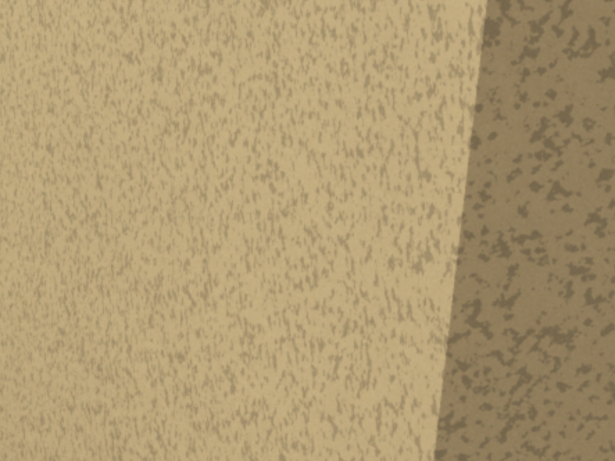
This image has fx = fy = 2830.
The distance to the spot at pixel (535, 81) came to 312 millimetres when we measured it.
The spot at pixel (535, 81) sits 312 millimetres from the camera.
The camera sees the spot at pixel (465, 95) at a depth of 313 millimetres.
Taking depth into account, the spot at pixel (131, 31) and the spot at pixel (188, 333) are 51 millimetres apart.
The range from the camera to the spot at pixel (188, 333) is 422 millimetres.
